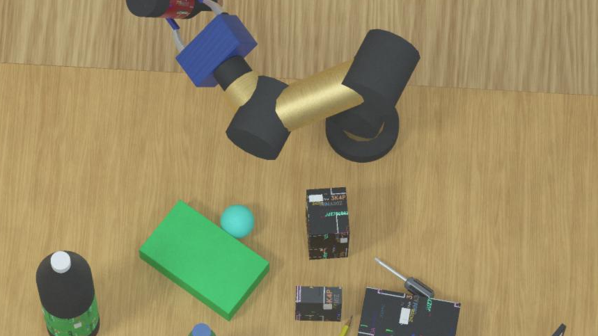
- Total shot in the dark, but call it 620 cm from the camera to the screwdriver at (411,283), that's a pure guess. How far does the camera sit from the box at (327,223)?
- Around 458 cm.
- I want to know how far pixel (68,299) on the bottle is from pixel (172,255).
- That's roughly 29 cm.
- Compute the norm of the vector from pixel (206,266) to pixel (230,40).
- My estimate is 38 cm.
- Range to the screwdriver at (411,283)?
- Looks like 465 cm.
